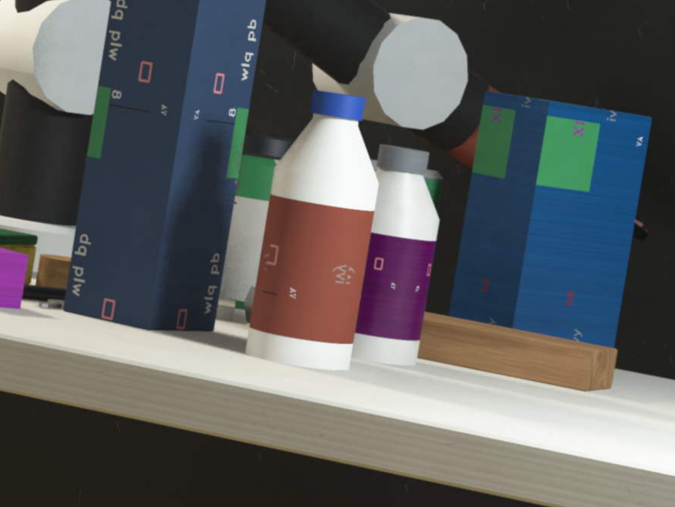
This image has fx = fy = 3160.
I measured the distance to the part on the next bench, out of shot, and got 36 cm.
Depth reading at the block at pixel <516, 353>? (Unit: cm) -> 191 cm, roughly.
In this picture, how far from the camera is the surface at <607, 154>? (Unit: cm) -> That's 200 cm.
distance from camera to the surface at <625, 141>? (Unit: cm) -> I'd say 201 cm.
